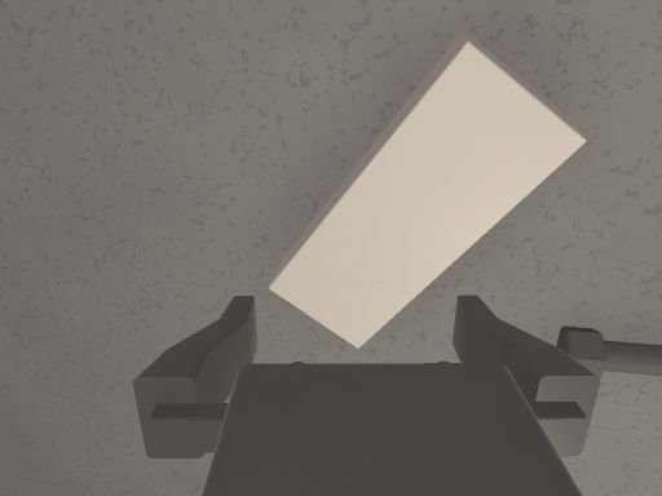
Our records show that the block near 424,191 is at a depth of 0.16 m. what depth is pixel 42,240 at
Approximately 0.248 m.
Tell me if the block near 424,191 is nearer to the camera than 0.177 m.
Yes.
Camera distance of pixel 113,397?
Approximately 0.308 m.
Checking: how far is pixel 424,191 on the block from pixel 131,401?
Approximately 0.25 m.
